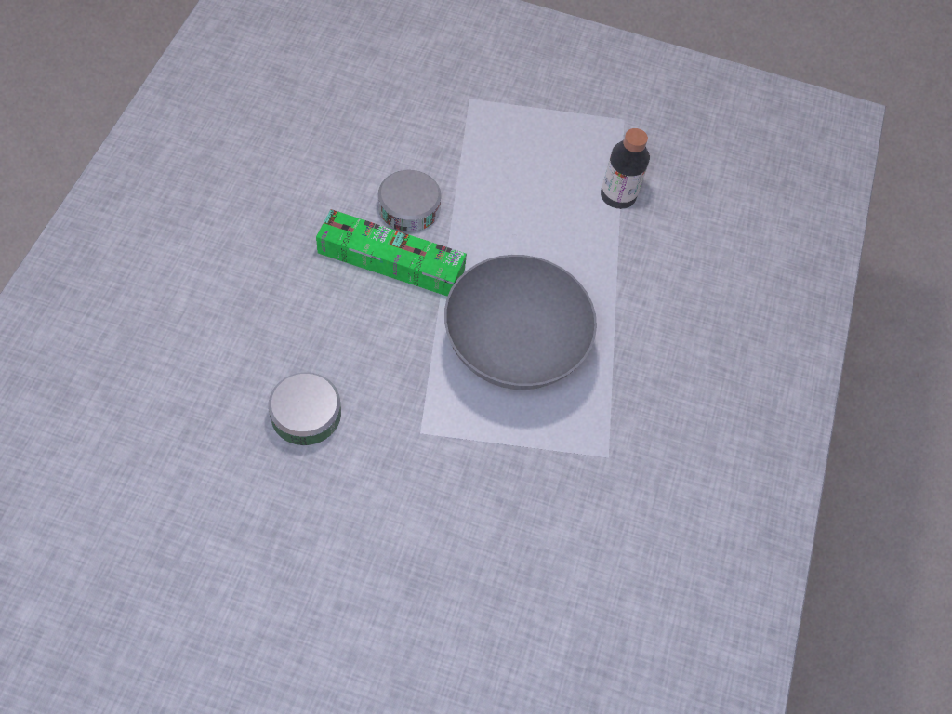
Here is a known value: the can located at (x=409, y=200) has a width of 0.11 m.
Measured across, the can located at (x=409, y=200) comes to 0.11 m.
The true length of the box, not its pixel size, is 0.26 m.
